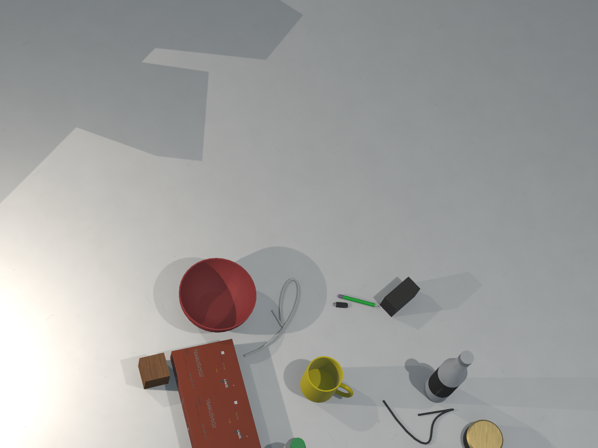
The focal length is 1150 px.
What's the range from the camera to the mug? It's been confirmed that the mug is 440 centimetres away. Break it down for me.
Depth = 440.0 cm (from the question)
Answer: 440.0 cm
